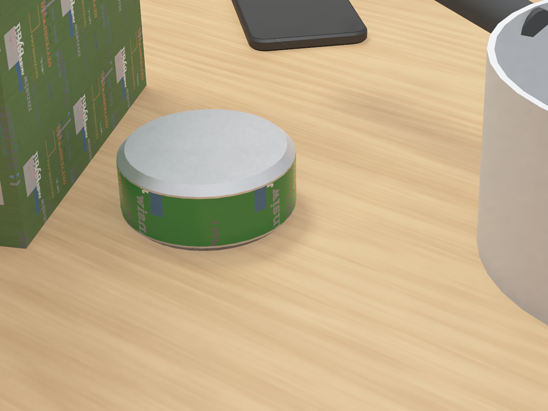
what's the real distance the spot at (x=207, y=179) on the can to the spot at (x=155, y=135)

Roughly 2 in

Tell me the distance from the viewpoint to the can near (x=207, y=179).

Roughly 20.2 in

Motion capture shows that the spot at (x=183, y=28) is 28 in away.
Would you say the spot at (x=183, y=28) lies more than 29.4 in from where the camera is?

No

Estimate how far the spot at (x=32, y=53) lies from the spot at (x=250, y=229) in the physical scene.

Roughly 4.6 in

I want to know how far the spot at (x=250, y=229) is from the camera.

Roughly 19.2 in

